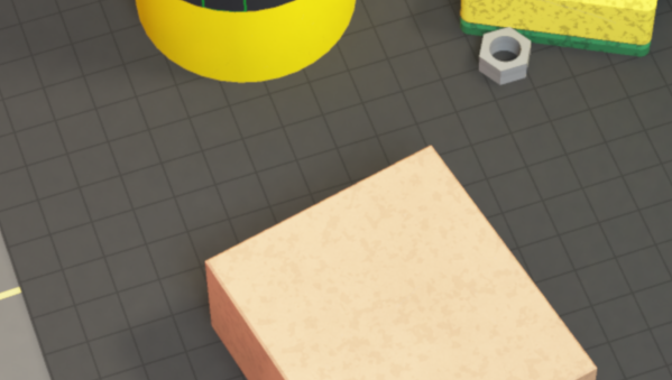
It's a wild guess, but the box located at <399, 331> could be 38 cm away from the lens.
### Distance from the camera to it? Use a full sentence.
The distance between the lens and the box located at <399, 331> is 81.9 cm.

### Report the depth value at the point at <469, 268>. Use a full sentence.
The scene depth at the point at <469, 268> is 83 cm.

